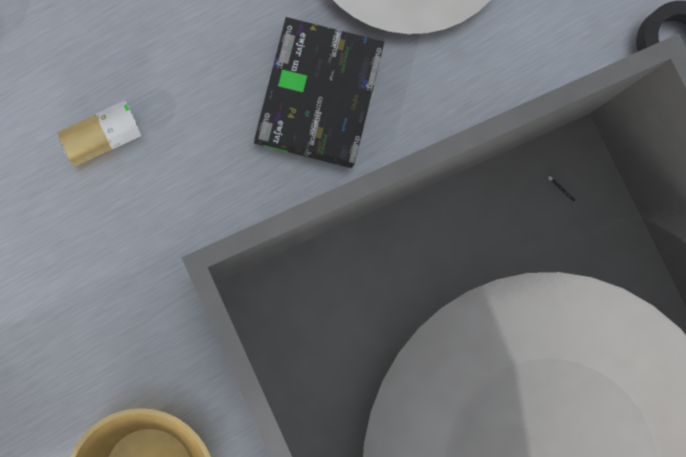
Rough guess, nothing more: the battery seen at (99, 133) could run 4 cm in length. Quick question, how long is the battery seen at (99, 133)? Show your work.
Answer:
Distance from the camera ~ 86.0 cm
Edges: (63, 150), (133, 118)
Size in pixels = sqrt((133 - 63)**2 + (150 - 118)**2) = 77 px
Focal length ~ 1310 px
Actual size = distance from the camera * size in pixels / focal length = 86.0 * 77 / 1310 = 5.1 cm
